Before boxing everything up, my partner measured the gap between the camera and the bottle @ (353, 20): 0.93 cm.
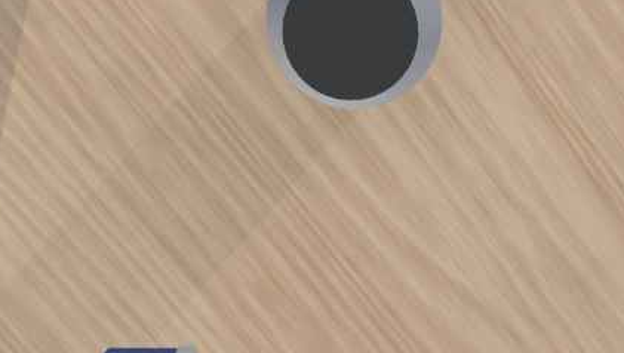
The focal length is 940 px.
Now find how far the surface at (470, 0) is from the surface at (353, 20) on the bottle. That's roughly 9.9 cm.
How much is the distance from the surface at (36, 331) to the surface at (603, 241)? roughly 19.6 cm
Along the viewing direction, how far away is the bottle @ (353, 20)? Roughly 20.6 cm. The 0.93 cm figure must have the wrong number or unit.
